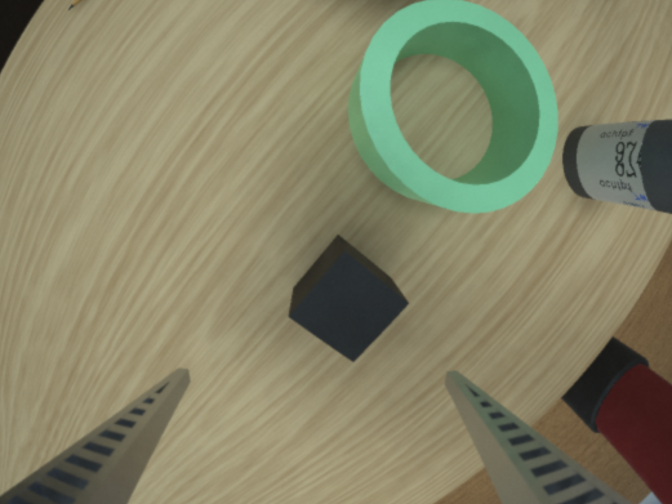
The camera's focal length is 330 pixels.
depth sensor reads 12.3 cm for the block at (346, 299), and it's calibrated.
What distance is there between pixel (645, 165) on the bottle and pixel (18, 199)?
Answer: About 31.9 cm
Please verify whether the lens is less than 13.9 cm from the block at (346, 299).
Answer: Yes
